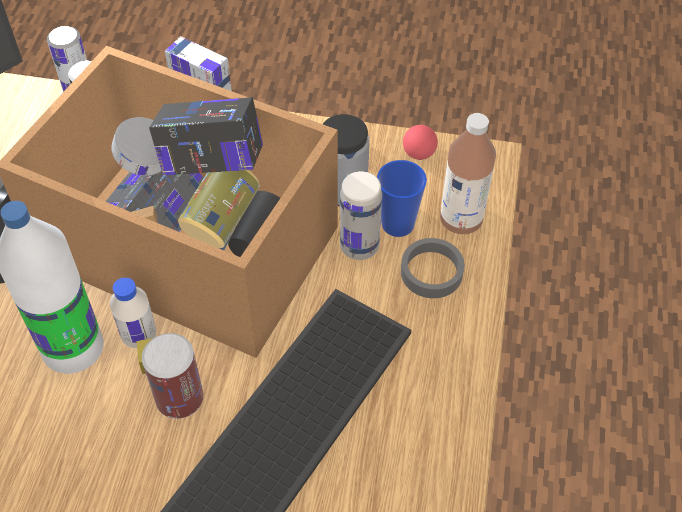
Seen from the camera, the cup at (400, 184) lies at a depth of 1.48 meters.
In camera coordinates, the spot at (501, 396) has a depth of 2.39 meters.
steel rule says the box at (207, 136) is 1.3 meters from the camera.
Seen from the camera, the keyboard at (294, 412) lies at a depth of 1.31 meters.
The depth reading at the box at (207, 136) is 1.3 meters.
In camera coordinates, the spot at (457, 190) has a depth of 1.42 meters.
